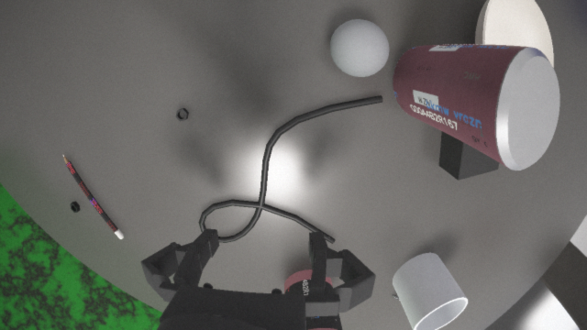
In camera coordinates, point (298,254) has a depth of 25.3 cm.
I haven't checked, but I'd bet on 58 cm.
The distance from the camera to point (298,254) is 25.3 cm.
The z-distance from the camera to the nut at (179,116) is 18.4 cm.
